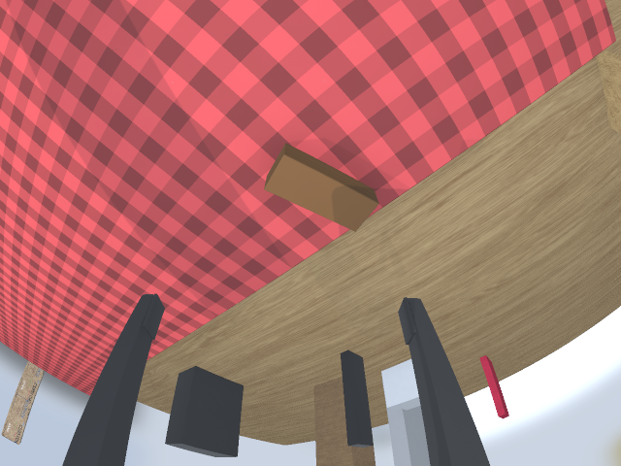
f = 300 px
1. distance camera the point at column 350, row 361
205cm.
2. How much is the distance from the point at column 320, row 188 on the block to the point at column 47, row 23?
26cm.
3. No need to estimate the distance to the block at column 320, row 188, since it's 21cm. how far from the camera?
21cm.
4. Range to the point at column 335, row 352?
215.3cm.
